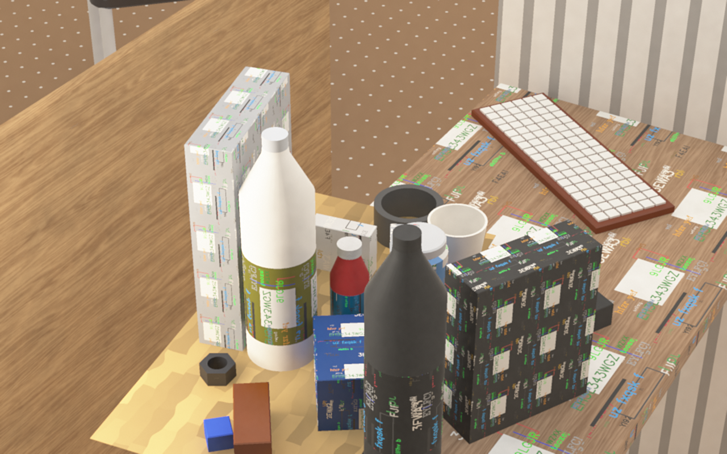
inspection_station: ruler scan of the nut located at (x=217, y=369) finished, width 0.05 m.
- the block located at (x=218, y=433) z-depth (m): 1.97
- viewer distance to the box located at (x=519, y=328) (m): 1.93
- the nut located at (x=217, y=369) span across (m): 0.05
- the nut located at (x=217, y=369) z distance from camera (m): 2.08
